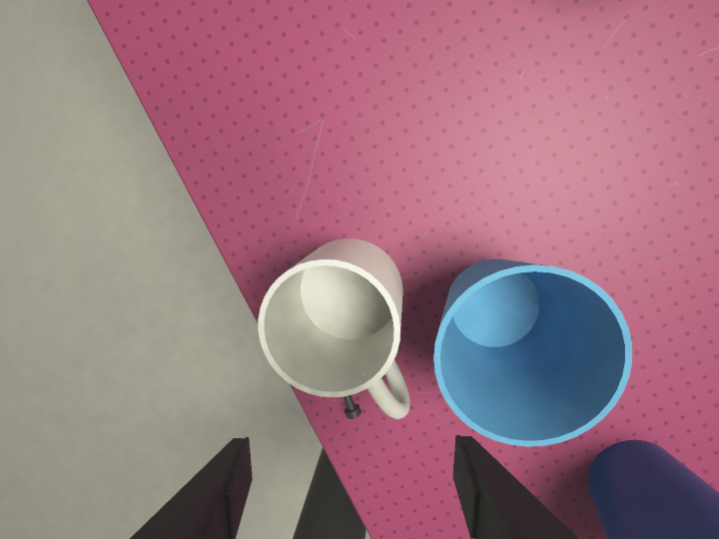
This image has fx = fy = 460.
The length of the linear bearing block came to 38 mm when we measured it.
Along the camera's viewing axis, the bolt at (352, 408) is 322 mm out.
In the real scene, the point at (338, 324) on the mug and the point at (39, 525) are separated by 1722 mm, point to point.
